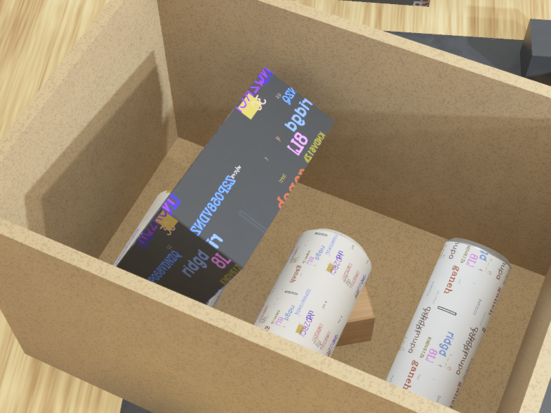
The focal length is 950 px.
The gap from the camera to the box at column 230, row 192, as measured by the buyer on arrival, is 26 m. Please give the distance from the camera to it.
26 m can't be right. It looks like about 26in.
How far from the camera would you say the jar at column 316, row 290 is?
It's roughly 27in from the lens.
